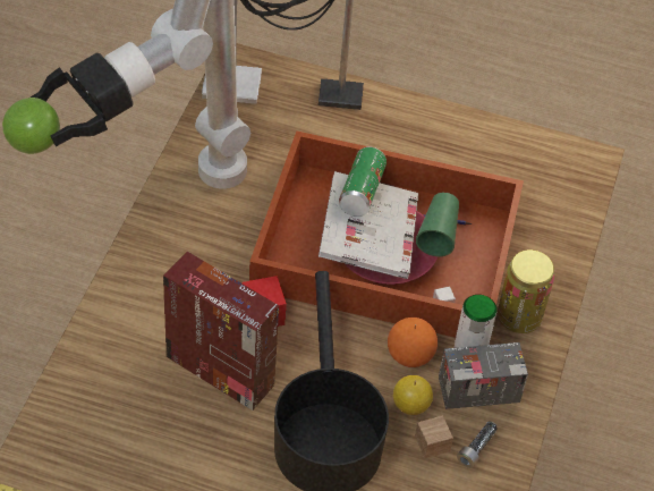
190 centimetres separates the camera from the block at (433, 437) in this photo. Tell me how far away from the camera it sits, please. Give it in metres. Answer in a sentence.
The block at (433, 437) sits 1.9 m from the camera.
